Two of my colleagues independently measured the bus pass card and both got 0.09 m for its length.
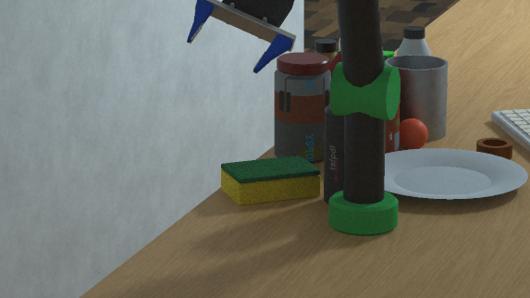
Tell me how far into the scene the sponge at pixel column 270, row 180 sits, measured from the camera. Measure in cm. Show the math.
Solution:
Actual size: about 12.2 cm
Edge pixels: (221, 185), (319, 175)
Size in pixels = sqrt((319 - 221)^2 + (185 - 175)^2) = 99 px
Focal length: about 1950 px
Depth = focal length * actual size / size in pixels = 1950 * 12.2 / 99 = 240.3 cm
